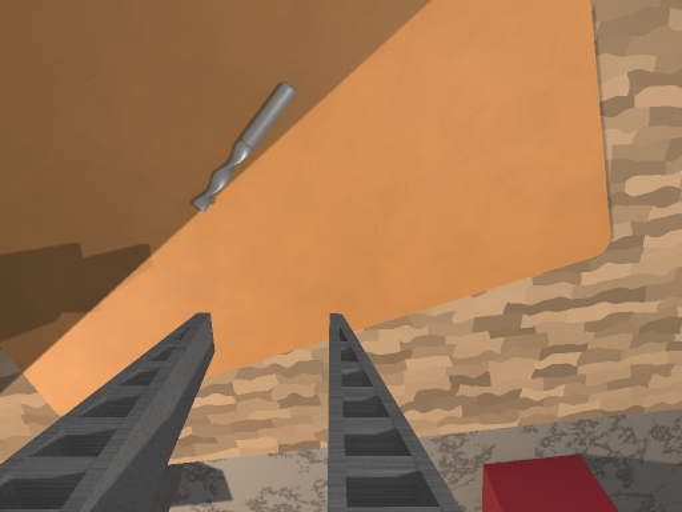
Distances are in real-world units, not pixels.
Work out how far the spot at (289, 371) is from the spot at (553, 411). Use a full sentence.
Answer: The direct distance between the spot at (289, 371) and the spot at (553, 411) works out to 28.7 centimeters.
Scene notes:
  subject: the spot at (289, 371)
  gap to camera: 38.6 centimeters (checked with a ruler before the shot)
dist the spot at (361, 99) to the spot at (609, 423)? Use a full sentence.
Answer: Between the spot at (361, 99) and the spot at (609, 423), the distance is 176 centimeters.
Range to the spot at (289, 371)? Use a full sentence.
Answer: The depth of the spot at (289, 371) is 38.6 centimeters.
